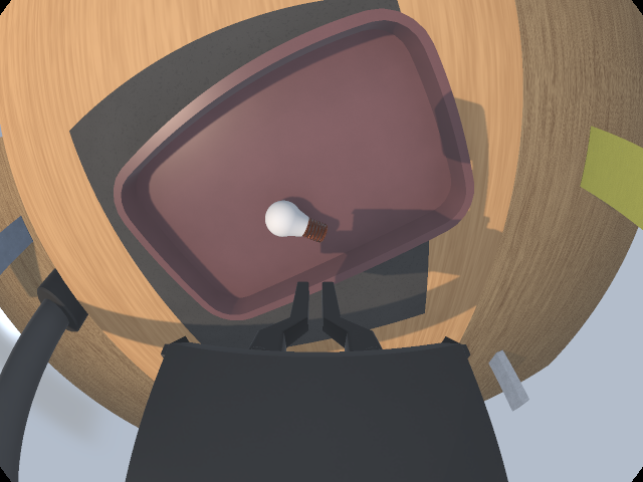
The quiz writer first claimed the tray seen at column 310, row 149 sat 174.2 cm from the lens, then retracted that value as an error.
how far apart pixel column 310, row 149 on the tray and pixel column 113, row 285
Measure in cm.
~24.8 cm

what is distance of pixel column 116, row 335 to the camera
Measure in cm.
~24.2 cm

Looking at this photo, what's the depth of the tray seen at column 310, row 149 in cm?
~14.5 cm

